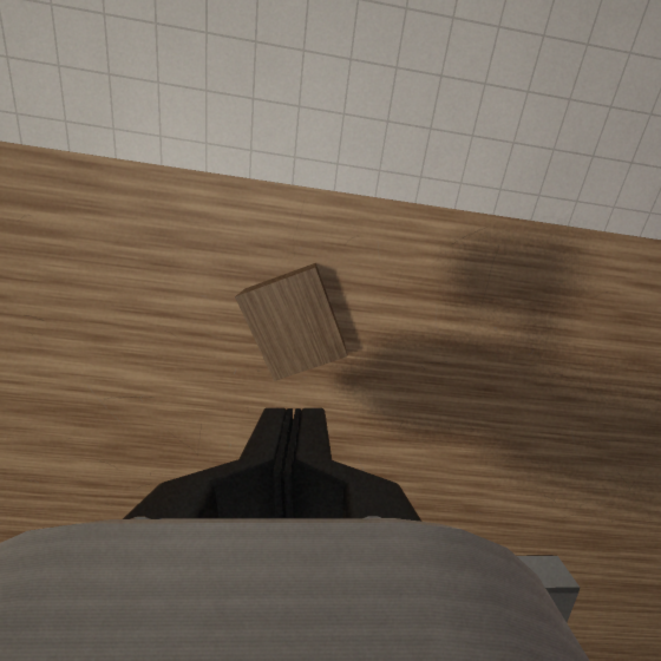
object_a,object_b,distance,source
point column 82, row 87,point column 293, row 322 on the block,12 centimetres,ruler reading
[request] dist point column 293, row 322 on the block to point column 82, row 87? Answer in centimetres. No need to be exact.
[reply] 12
